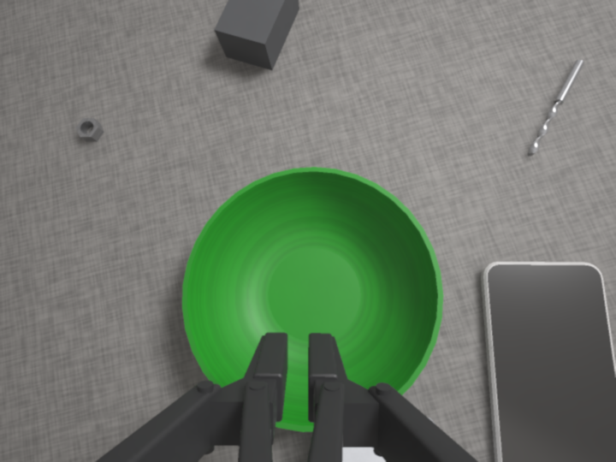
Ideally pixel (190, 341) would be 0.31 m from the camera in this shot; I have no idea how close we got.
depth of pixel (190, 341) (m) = 0.23
